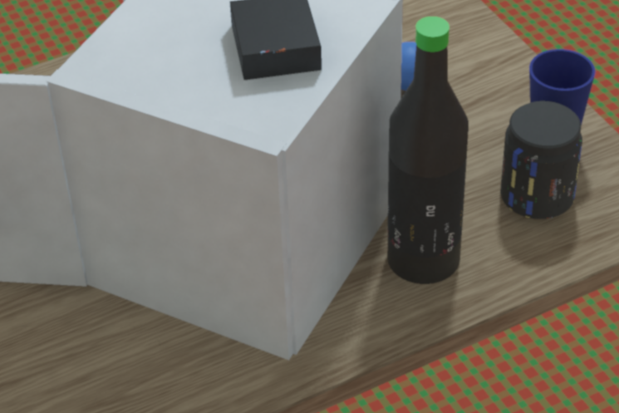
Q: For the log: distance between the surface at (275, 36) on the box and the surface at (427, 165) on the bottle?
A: approximately 0.6 ft
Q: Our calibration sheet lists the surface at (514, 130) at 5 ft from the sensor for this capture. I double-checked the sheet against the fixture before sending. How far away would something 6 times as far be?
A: 30 ft
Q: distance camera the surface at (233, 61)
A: approximately 4.4 ft
